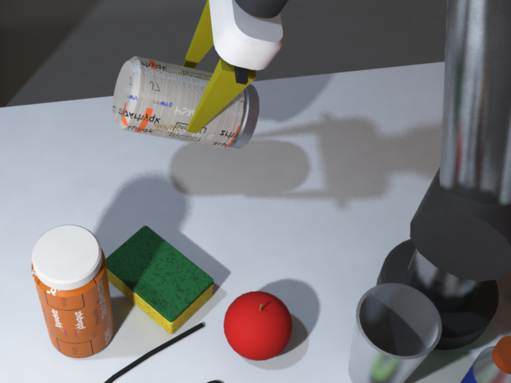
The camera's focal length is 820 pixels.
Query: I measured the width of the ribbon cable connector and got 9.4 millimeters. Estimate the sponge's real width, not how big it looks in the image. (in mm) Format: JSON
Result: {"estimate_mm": 69}
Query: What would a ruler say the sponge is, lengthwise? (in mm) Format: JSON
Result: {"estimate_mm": 103}
